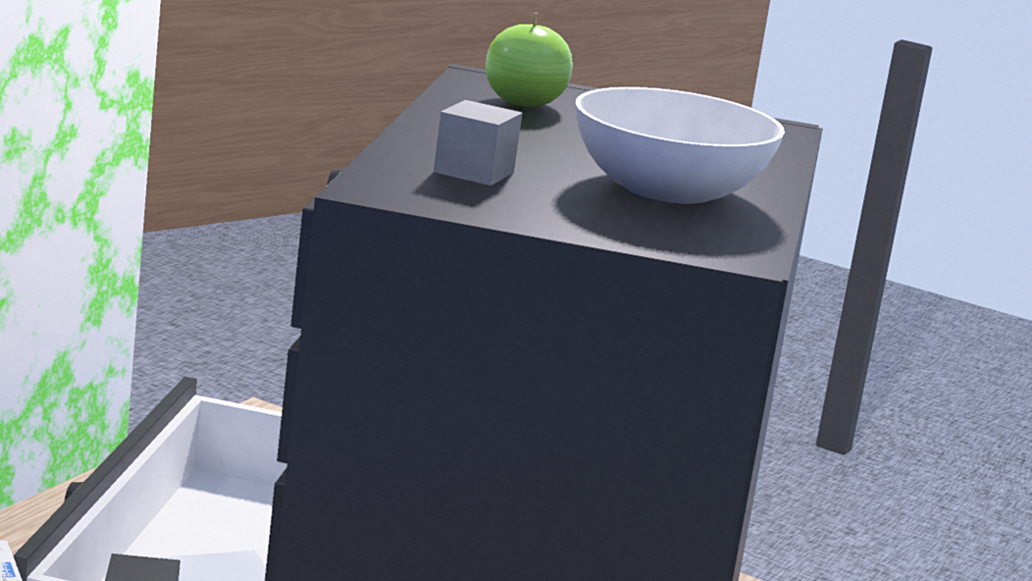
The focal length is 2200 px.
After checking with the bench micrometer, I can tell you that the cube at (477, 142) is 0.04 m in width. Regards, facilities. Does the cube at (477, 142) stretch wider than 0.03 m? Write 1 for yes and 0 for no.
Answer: 1
